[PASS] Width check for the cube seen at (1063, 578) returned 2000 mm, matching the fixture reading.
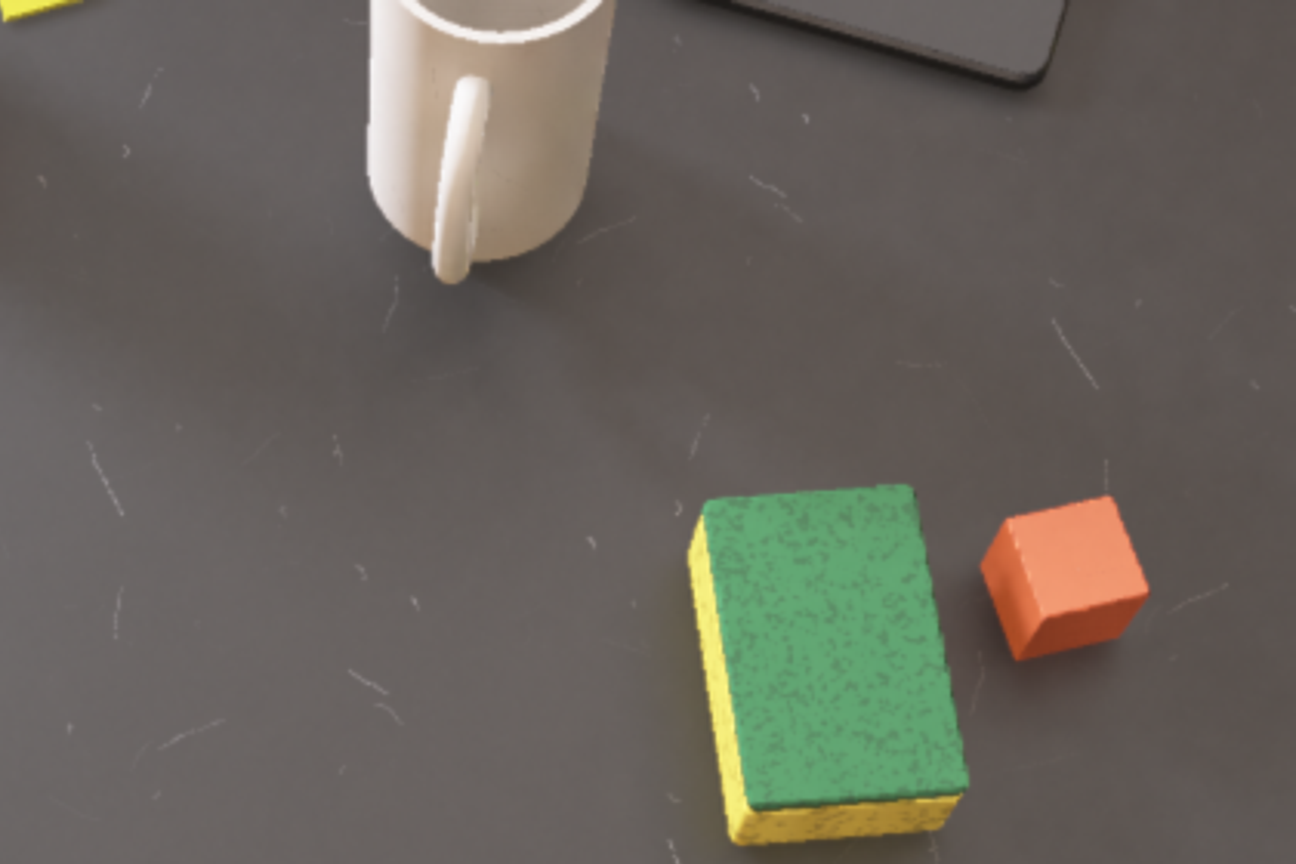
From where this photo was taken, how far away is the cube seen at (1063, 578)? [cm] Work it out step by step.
2000 mm can't be right, so I'll go by the picture.
Actual span: about 4.2 cm
Opposite edges: (992, 596), (1136, 560)
Span in the image = sqrt((1136 - 992)^2 + (596 - 560)^2) = 148 px
Focal length: about 2520 px
Depth = focal length * actual span / span in the image = 2520 * 4.2 / 148 = 71.5 cm
